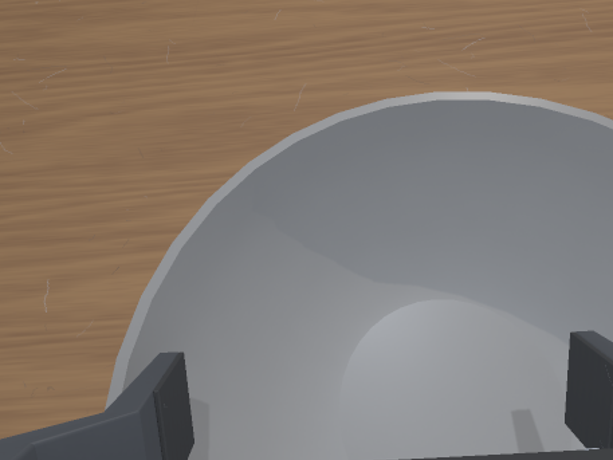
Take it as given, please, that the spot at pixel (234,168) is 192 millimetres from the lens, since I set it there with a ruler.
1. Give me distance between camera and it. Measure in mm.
192
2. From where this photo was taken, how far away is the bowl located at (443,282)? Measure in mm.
157
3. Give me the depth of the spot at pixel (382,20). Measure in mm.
220
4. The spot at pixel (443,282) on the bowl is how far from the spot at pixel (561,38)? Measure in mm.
144
